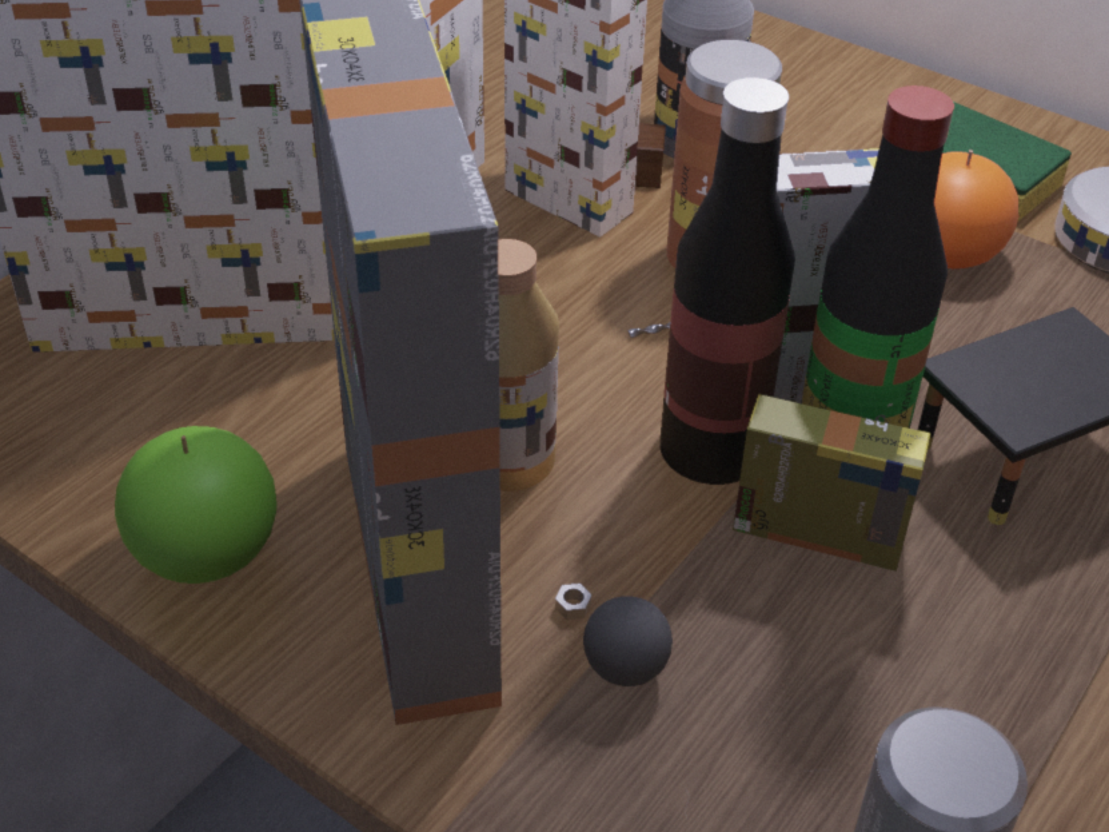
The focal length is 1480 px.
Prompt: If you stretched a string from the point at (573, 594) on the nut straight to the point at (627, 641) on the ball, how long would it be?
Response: 73 mm

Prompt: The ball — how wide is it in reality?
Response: 41 mm

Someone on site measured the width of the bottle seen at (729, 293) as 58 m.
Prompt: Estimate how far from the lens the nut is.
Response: 757 mm

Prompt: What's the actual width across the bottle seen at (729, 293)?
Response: That 58 m doesn't fit this picture. I'd estimate 58 mm.

